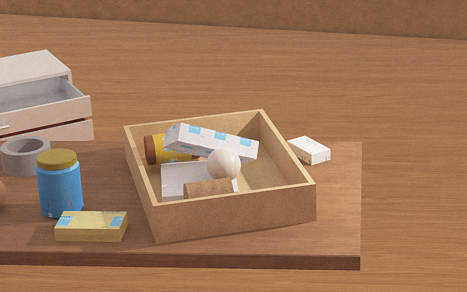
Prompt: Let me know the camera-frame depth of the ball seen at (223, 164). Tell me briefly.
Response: The ball seen at (223, 164) sits 7 ft from the camera.

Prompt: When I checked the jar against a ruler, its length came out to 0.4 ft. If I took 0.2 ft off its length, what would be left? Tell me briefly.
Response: That comes to 0.2 ft.

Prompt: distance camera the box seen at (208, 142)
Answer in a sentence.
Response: In camera coordinates, the box seen at (208, 142) has a depth of 7.1 ft.

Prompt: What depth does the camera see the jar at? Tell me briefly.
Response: The jar is at a depth of 6.9 ft.

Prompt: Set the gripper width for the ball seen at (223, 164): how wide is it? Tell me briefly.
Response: Width-wise, the ball seen at (223, 164) comes in at 0.2 ft.

